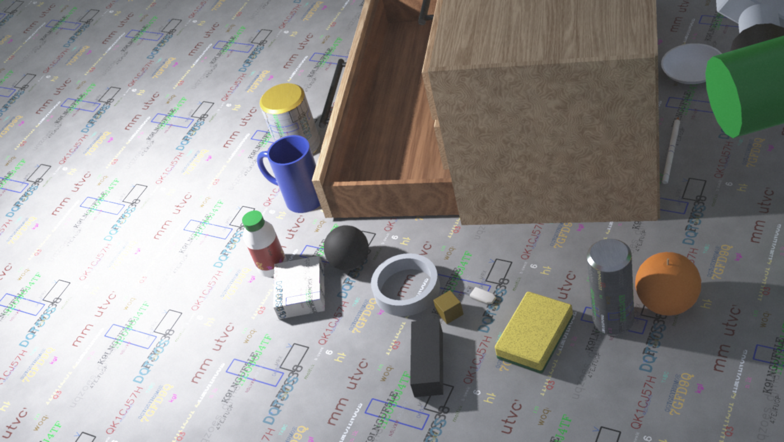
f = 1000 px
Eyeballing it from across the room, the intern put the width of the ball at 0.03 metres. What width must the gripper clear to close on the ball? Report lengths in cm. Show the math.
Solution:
Distance ≈ 142.1 cm
Endpoints: (323, 247), (368, 247)
Size in pixels = 368 - 323 = 45 px
True size = distance * size in pixels / focal length = 142.1 * 45 / 1000 = 6.4 cm
